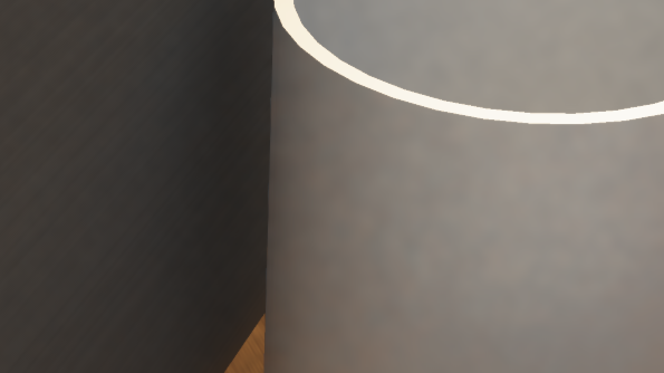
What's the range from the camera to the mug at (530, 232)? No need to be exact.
30 cm

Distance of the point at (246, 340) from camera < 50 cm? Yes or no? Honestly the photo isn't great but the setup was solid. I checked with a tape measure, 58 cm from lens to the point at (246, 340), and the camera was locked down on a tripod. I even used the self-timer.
No

